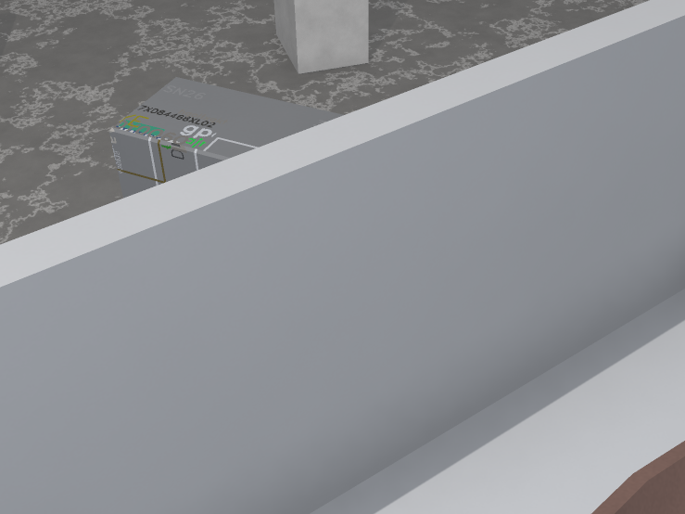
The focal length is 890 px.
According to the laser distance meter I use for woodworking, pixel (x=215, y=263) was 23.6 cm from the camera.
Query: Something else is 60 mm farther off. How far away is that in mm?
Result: 296 mm
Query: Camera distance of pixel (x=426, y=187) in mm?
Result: roughly 271 mm
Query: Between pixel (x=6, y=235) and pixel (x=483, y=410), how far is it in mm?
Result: roughly 1903 mm
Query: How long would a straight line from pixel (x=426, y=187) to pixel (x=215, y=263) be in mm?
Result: roughly 73 mm
